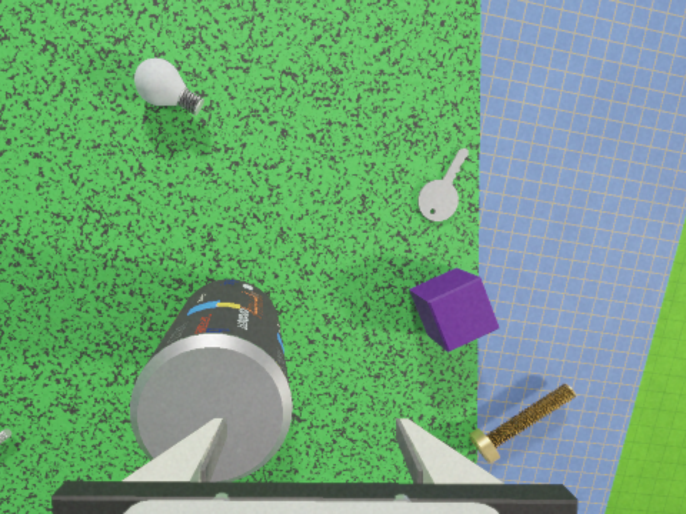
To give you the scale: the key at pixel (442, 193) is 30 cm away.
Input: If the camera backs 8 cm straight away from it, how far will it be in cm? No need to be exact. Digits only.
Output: 38
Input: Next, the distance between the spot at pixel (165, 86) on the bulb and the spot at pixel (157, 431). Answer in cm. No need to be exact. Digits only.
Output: 18
